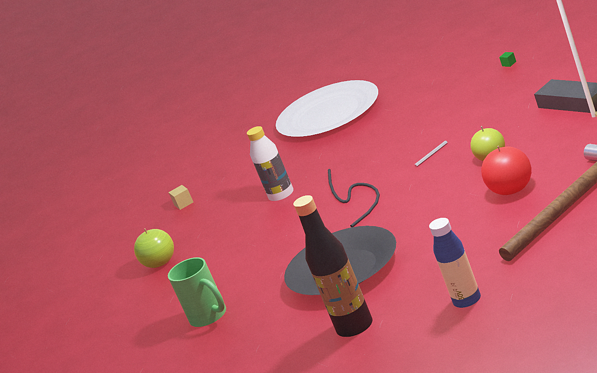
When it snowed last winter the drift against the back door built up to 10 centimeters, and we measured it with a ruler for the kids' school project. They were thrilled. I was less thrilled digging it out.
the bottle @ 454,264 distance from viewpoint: 222 centimeters
